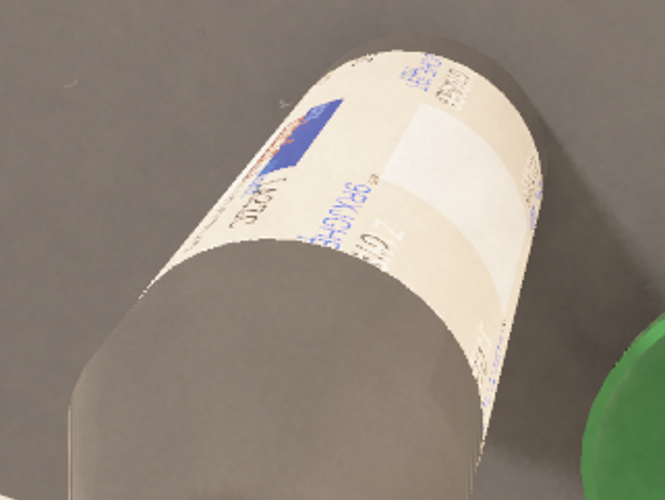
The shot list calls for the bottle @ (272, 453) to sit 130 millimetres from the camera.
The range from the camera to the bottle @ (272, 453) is 157 millimetres.
